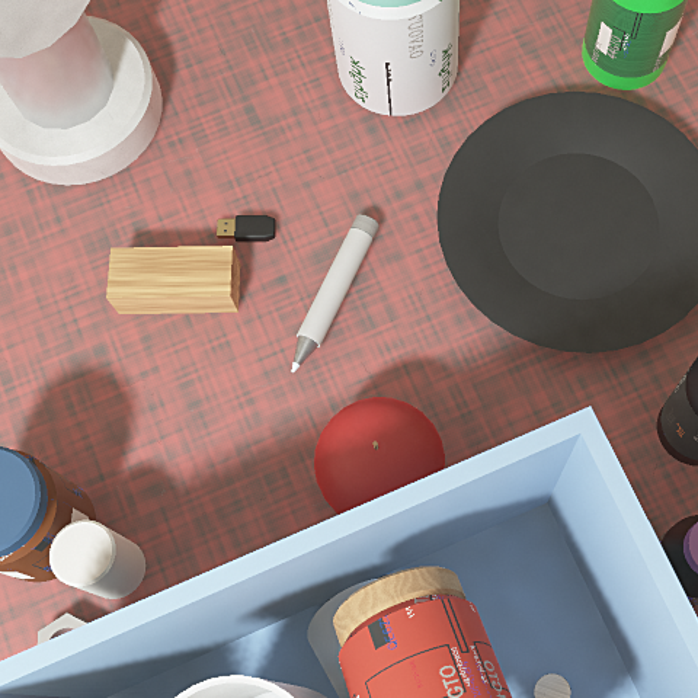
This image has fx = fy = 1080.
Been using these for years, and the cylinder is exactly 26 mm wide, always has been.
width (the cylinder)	26 mm
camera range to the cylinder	449 mm
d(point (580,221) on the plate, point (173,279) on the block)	204 mm
